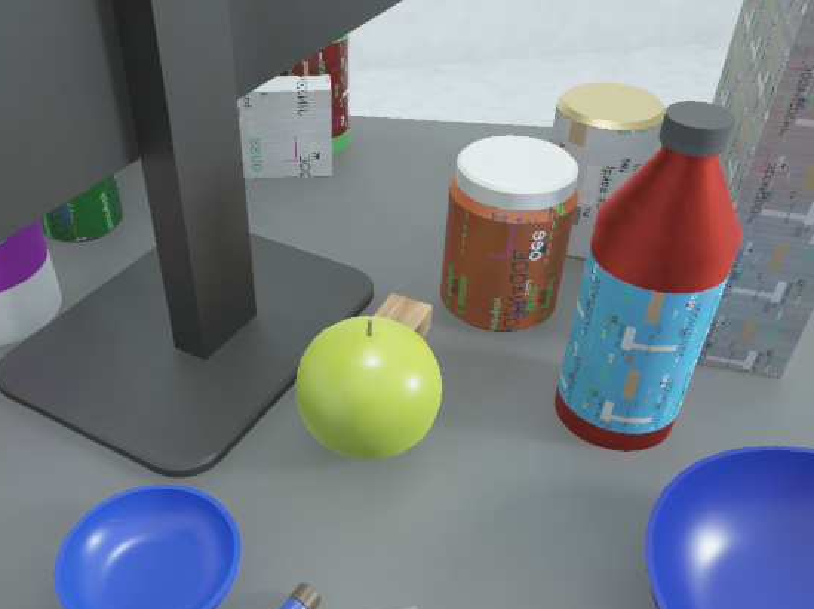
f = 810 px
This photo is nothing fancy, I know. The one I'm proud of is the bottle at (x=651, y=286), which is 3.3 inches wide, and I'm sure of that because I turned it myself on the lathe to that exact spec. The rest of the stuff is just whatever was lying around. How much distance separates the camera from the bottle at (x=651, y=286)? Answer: about 19.4 inches
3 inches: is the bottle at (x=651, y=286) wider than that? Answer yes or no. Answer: yes
